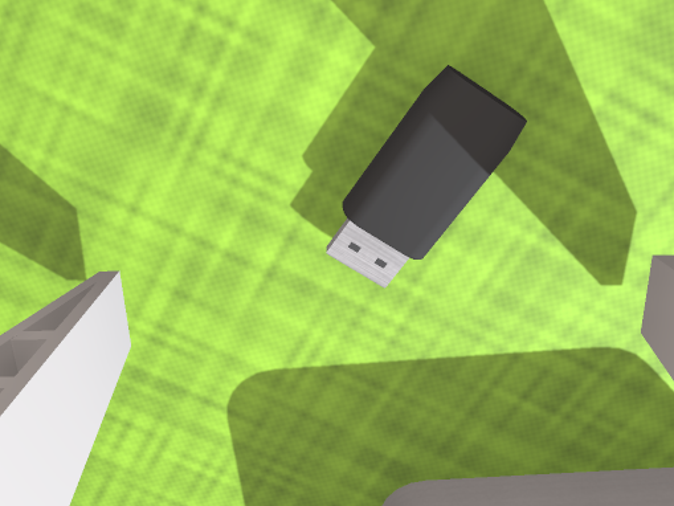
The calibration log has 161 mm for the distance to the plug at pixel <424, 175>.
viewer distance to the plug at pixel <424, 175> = 161 mm
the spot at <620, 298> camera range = 189 mm
